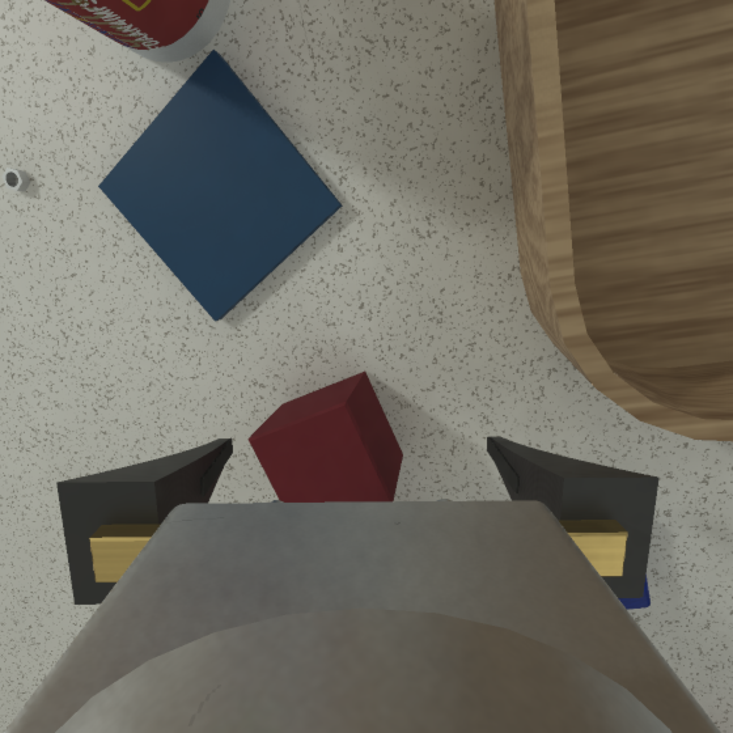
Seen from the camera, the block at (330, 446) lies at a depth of 0.195 m.
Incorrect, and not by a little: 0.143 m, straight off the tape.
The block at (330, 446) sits 0.143 m from the camera.
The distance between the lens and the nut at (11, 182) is 0.173 m.
